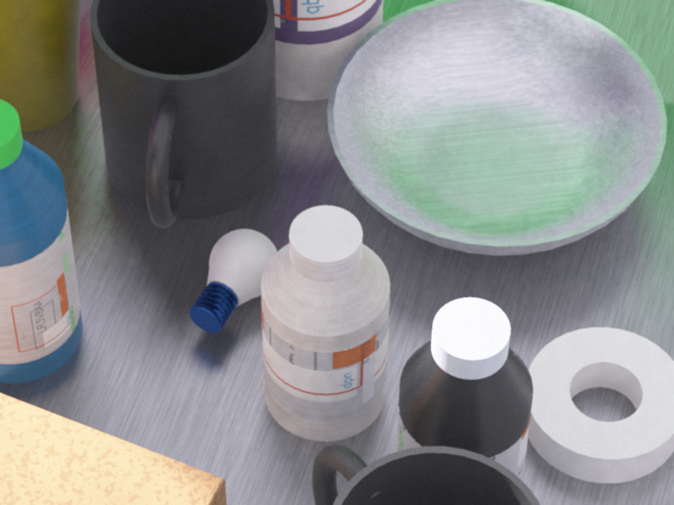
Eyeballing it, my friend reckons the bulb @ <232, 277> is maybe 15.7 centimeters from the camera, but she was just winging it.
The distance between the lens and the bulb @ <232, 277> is 103.8 centimeters.
